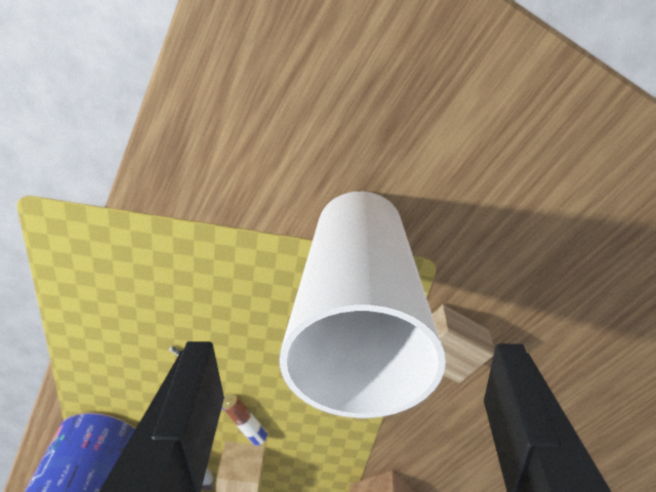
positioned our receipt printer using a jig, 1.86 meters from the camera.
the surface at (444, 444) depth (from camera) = 0.44 meters
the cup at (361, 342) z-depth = 0.27 meters
